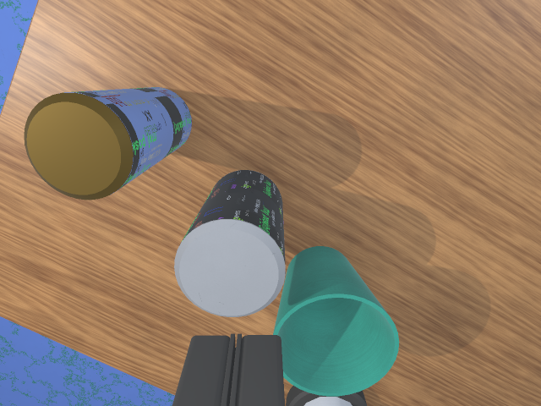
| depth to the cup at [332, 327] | 12 in. |
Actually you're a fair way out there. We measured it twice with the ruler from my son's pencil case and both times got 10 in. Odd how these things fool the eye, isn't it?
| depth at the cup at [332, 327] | 10 in. |
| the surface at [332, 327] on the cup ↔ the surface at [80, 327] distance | 8 in. |
